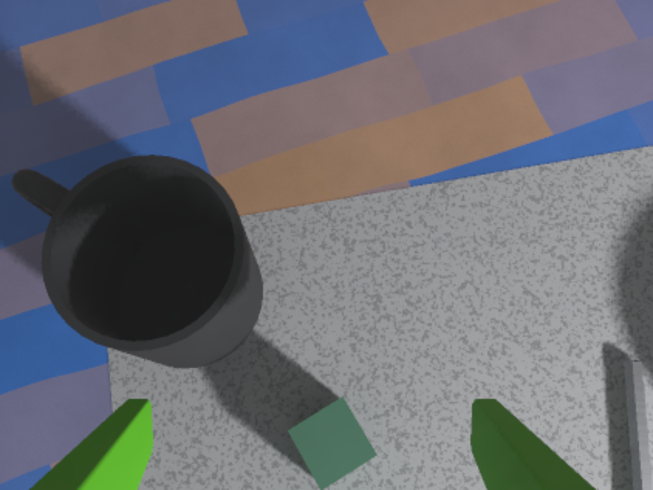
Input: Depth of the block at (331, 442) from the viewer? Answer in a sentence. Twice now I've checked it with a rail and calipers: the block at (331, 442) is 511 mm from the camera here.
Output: The depth at the block at (331, 442) is 511 mm.
